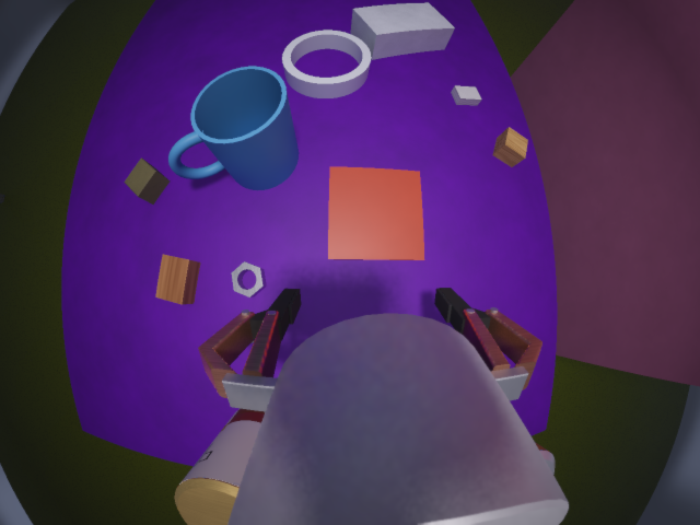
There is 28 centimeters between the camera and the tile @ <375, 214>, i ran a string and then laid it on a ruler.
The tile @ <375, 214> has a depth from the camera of 28 centimeters.
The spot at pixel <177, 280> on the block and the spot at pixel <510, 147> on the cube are 39.6 centimeters apart.
